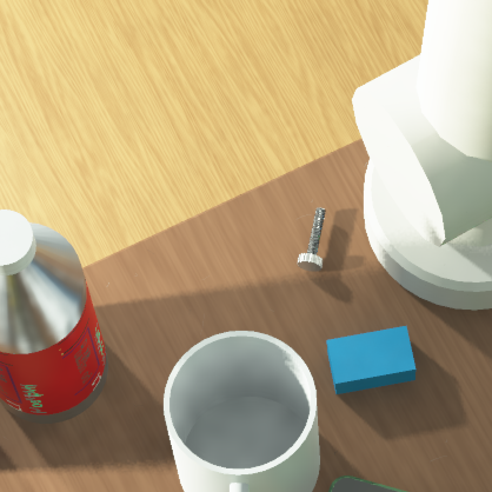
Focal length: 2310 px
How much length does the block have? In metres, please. 0.05 m
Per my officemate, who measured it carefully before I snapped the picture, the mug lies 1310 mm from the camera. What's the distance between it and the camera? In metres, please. 1.31 m
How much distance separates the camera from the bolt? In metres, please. 1.34 m
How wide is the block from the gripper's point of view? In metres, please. 0.03 m
